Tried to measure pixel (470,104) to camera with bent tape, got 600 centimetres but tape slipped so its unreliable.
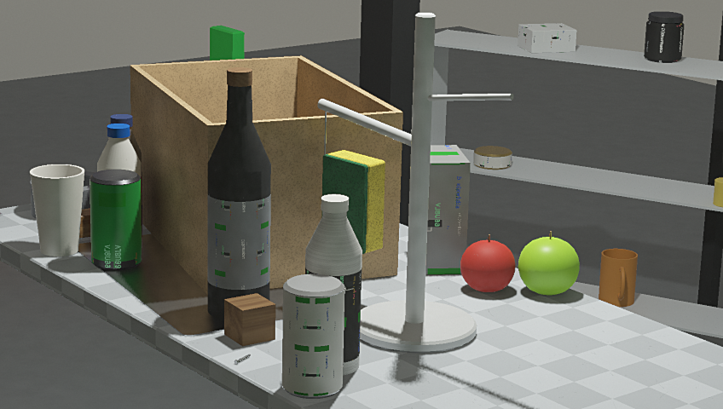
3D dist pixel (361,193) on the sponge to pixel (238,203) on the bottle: 15 centimetres
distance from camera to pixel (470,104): 676 centimetres
